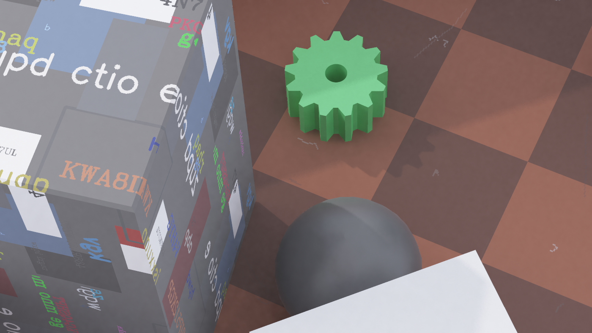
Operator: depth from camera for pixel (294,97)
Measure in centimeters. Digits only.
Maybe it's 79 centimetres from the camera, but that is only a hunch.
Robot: 41
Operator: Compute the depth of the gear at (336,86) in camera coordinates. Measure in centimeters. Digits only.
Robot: 40.7
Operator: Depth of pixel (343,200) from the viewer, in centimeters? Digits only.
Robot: 36.4
